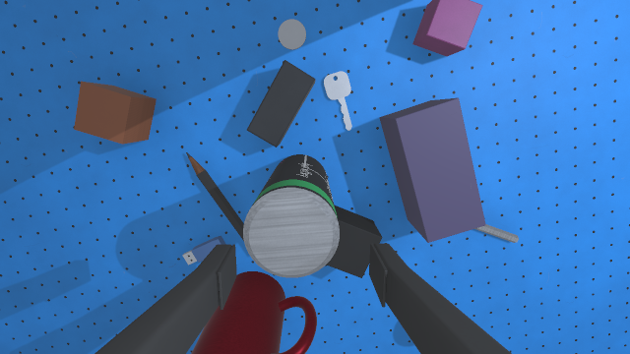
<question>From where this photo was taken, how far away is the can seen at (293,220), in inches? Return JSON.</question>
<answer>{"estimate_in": 6.1}</answer>
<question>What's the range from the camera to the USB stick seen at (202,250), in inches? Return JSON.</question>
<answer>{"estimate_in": 11.5}</answer>
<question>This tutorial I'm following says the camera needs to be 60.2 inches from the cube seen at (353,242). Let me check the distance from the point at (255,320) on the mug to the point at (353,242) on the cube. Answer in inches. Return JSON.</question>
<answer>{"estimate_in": 4.1}</answer>
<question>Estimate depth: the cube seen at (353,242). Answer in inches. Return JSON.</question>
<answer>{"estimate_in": 10.1}</answer>
